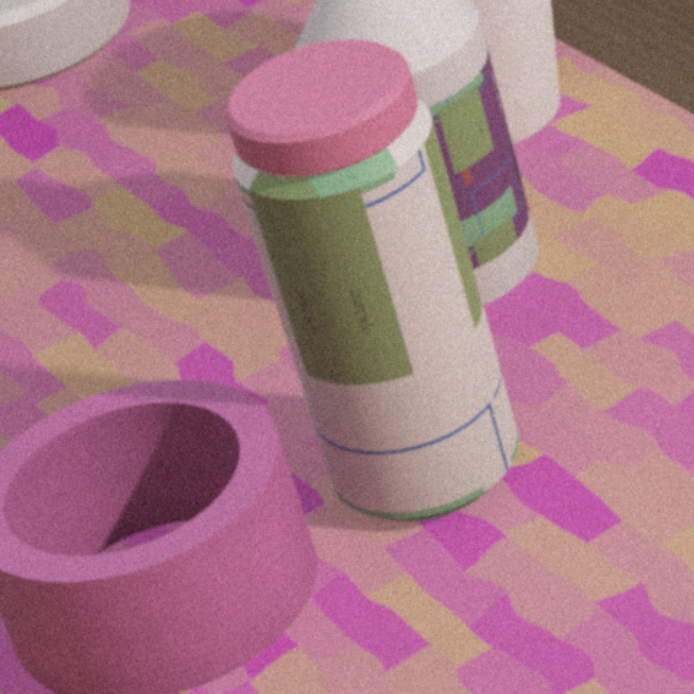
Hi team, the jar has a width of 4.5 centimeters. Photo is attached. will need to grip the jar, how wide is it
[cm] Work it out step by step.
Actual size = 4.5 cm (from the question)
Answer: 4.5 cm
